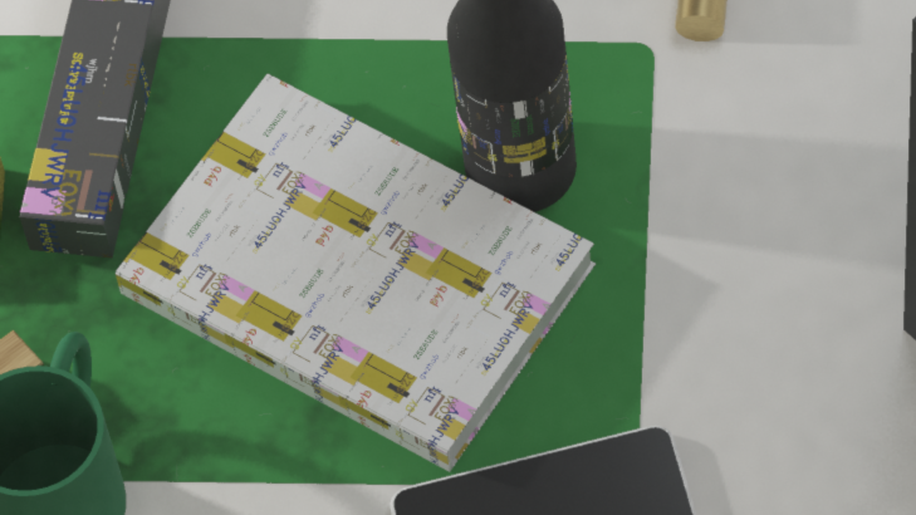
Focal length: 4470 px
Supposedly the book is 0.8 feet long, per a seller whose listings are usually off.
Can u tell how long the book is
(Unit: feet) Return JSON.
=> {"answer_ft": 0.7}
